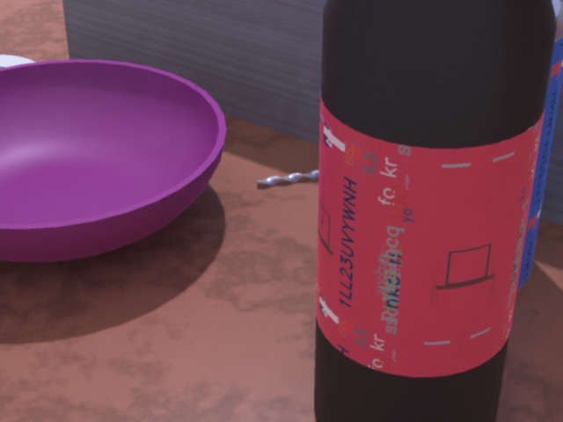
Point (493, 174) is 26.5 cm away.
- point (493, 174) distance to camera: 26.5 cm
